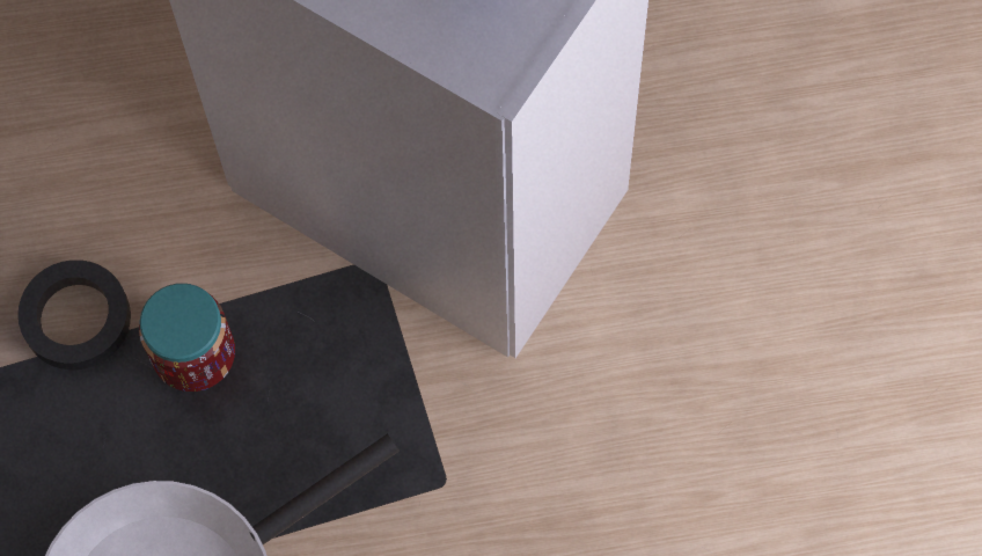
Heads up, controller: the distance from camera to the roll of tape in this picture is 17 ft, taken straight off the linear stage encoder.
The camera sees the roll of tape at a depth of 17 ft.
